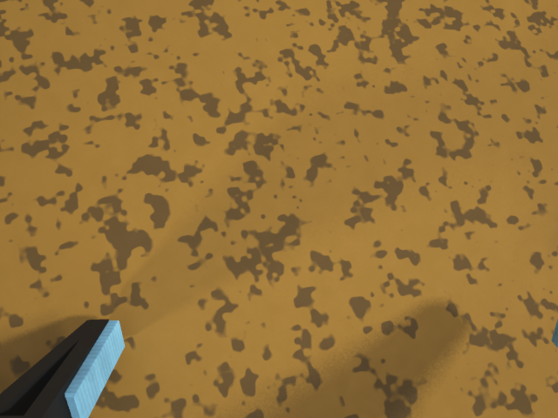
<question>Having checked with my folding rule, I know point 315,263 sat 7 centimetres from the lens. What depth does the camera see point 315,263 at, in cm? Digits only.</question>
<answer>7</answer>
